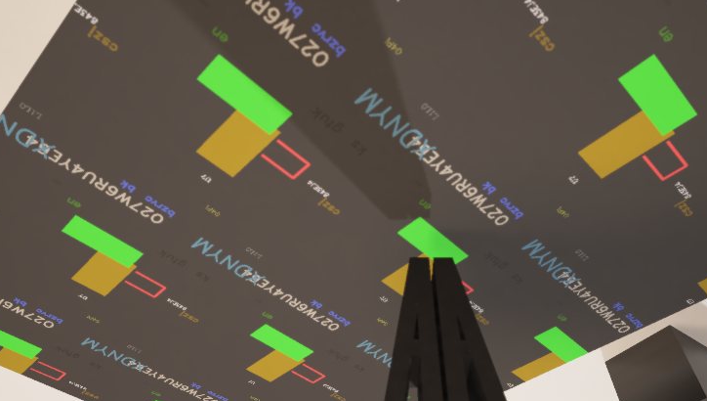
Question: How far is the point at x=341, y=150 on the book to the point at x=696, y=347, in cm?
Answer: About 14 cm.

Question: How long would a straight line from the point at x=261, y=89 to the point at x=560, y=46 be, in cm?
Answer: Roughly 5.4 cm.

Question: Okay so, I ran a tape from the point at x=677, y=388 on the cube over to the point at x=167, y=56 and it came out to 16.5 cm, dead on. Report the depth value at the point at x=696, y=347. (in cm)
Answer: That's 17.7 cm.

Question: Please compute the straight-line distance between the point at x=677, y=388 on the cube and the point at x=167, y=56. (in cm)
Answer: I get 16.5 cm.

